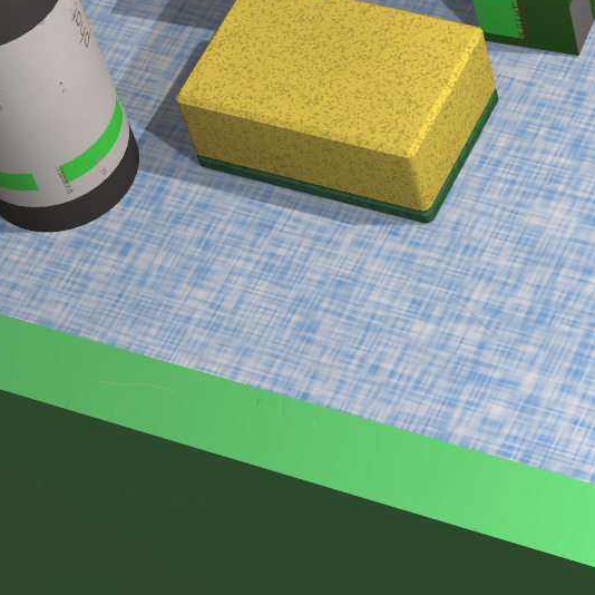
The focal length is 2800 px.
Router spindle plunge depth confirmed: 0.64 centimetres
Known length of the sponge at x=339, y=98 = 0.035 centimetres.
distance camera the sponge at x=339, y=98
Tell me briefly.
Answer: Looks like 98 centimetres.
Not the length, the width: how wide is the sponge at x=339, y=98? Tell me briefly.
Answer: Approximately 7 centimetres.
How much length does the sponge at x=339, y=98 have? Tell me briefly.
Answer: It looks closer to 11 centimetres, so I'd double-check that 0.035 centimetres.
